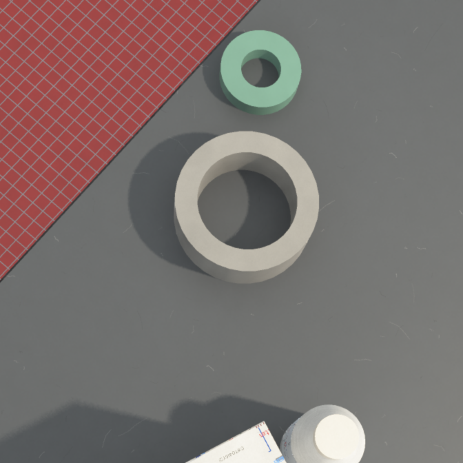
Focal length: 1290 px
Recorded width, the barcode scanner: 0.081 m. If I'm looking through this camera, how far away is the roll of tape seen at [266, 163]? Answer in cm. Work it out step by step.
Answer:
True size ≈ 10.8 cm
Endpoints: (175, 195), (316, 219)
Size in the image = √((316 - 175)² + (219 - 195)²) = 143 px
Distance from the camera = focal length × true size / size in the image = 1290 × 10.8 / 143 = 97.4 cm
